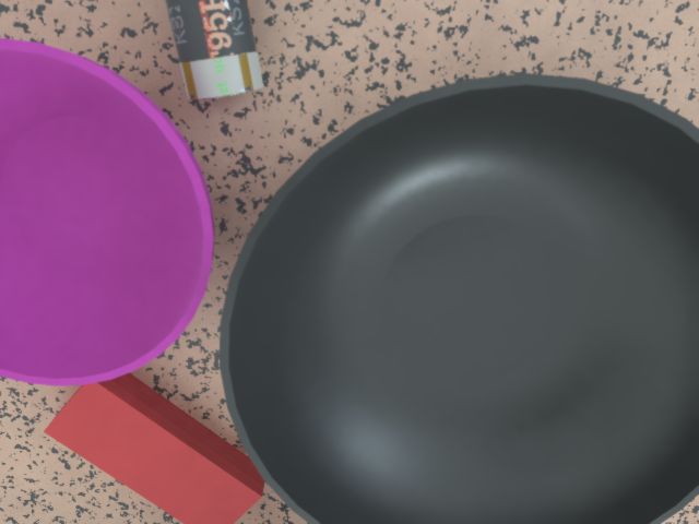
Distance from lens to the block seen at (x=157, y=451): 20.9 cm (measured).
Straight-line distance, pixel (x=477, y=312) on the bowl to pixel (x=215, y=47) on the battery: 11.5 cm.
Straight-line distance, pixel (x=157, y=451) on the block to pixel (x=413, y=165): 13 cm.
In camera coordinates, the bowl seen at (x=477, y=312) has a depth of 20.3 cm.
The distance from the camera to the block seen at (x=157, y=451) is 20.9 cm.
